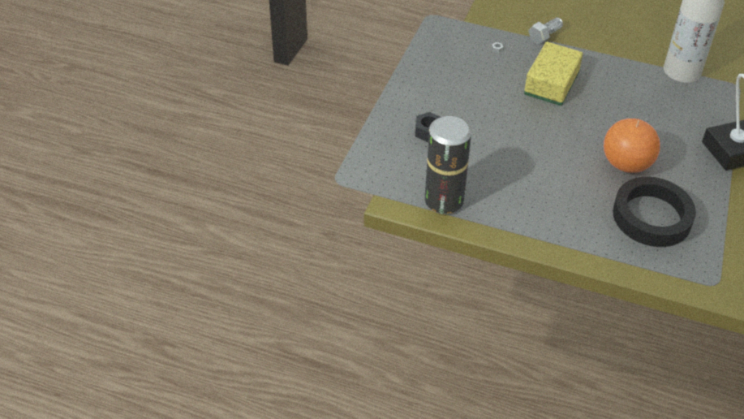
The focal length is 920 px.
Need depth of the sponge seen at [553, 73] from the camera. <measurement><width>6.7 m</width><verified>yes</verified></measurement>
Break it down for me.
6.7 m can't be right, so I'll go by the picture.
True span ≈ 6.7 cm
Opposite edges: (532, 66), (574, 80)
Span in pixels = √((574 - 532)² + (80 - 66)²) = 44 px
Distance = focal length × true span / span in pixels = 920 × 6.7 / 44 = 140.1 cm
